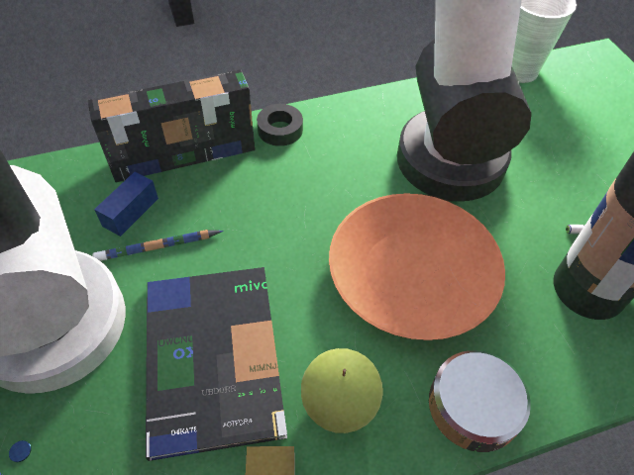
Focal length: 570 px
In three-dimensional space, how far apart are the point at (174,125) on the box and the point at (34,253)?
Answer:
26 centimeters
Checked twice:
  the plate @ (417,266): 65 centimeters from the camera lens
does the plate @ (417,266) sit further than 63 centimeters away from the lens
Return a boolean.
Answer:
True
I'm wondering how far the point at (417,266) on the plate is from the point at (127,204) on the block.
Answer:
34 centimeters
